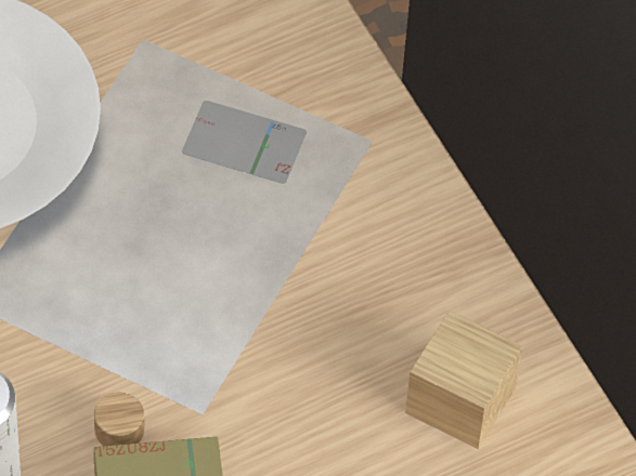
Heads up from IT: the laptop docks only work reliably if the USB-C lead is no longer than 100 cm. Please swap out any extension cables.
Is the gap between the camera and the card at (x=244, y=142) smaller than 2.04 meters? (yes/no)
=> no
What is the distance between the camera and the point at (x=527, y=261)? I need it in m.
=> 3.29
